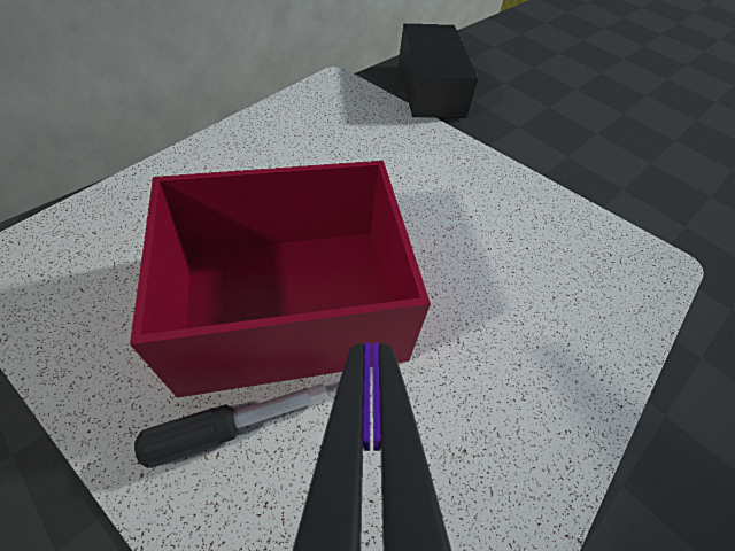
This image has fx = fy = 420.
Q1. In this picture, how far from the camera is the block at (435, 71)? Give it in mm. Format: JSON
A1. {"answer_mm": 395}

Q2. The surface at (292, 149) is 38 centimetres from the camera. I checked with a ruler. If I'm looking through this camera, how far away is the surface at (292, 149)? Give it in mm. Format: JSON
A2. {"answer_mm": 380}

